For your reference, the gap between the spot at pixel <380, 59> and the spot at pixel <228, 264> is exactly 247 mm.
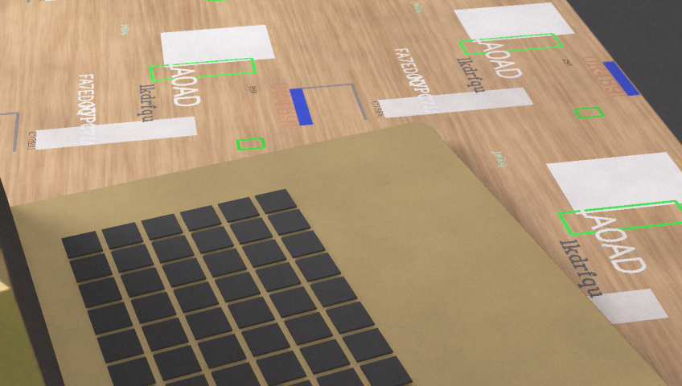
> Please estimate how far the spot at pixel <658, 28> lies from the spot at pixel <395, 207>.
The Euclidean distance from the spot at pixel <658, 28> to the spot at pixel <395, 207> measures 1952 mm.
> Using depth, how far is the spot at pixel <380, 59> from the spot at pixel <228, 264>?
As the crow flies, the spot at pixel <380, 59> to the spot at pixel <228, 264> is 247 mm.
